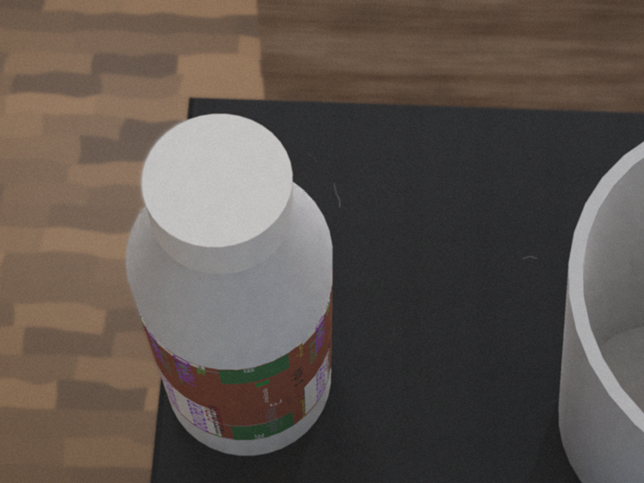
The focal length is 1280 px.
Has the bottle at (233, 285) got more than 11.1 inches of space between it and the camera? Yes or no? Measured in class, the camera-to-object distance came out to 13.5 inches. yes
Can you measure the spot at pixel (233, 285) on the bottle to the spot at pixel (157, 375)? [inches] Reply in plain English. Straight-line distance, the spot at pixel (233, 285) on the bottle to the spot at pixel (157, 375): 50.1 inches.
